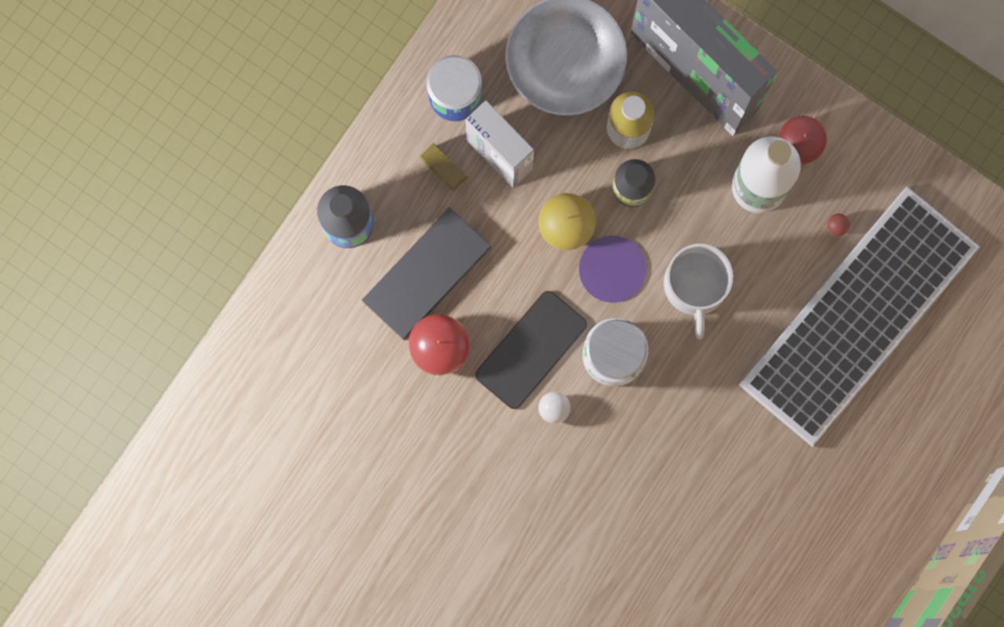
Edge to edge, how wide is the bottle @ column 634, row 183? 0.05 meters.
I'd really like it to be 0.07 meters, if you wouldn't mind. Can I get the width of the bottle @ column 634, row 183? 0.05 meters.
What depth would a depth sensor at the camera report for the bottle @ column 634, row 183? 3.95 meters.
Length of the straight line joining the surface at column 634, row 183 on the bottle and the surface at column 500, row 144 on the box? 0.19 meters.
